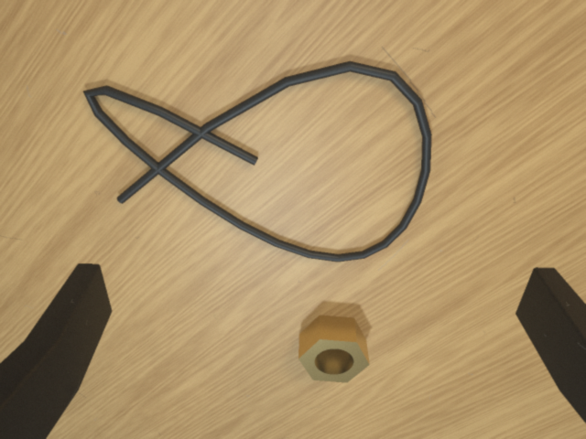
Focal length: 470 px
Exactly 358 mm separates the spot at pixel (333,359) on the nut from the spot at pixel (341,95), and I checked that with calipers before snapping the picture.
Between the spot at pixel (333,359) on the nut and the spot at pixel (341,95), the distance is 358 mm.
